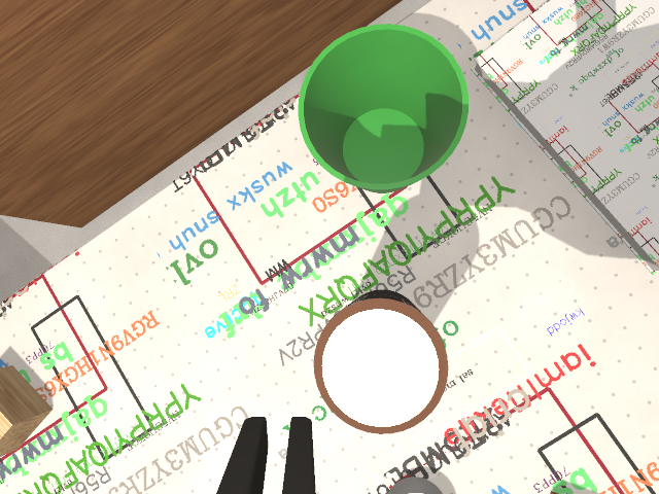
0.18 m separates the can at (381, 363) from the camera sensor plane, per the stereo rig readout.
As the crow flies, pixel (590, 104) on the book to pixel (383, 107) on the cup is 0.13 m.
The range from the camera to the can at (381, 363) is 0.18 m.
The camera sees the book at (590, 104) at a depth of 0.29 m.
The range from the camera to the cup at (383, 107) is 0.32 m.
